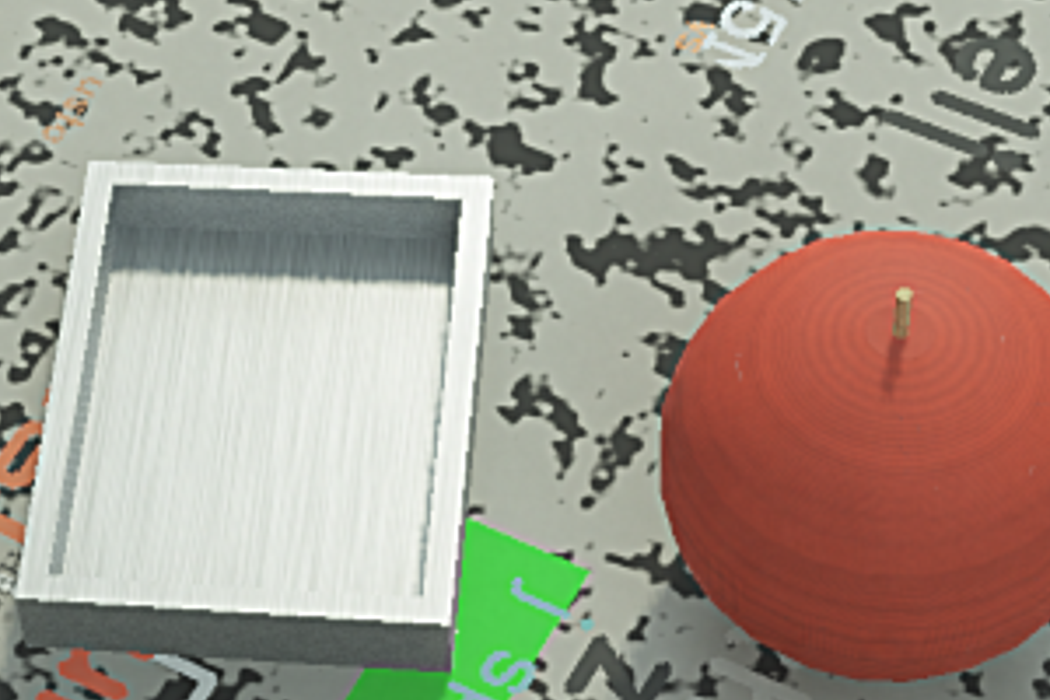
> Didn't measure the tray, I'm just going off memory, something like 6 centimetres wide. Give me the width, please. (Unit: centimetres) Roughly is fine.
About 8 centimetres across.
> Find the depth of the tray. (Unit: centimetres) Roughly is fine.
Estimated at 75 centimetres.
